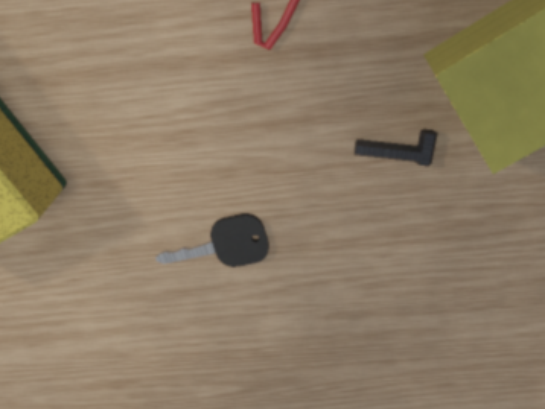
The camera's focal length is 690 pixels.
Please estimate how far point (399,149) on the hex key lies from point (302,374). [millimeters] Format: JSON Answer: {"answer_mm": 144}
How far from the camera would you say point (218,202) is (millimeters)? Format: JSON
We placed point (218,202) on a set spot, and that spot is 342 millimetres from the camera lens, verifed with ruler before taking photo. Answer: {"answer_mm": 342}
